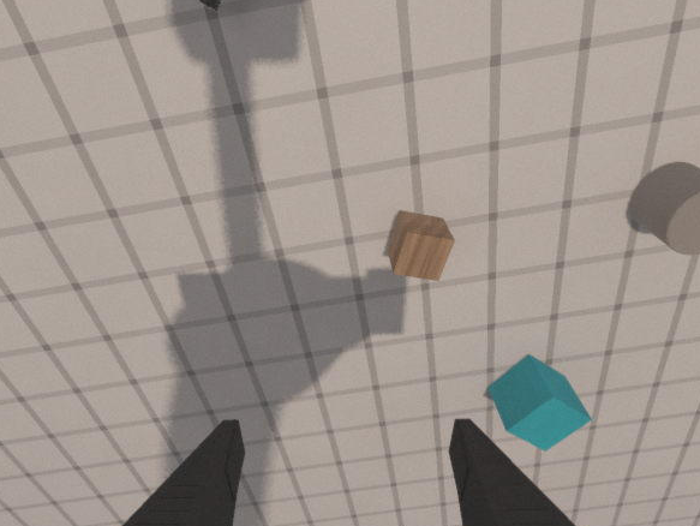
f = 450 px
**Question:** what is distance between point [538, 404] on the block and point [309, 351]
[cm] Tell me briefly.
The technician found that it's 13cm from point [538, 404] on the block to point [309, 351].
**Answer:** A string stretched from point [538, 404] on the block to point [309, 351] would measure 13 centimetres.

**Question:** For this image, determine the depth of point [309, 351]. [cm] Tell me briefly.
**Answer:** Seen from the camera, point [309, 351] lies at a depth of 26.2 centimetres.

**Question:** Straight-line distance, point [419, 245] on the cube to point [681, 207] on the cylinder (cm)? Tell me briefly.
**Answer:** Point [419, 245] on the cube and point [681, 207] on the cylinder are 10.9 centimetres apart.

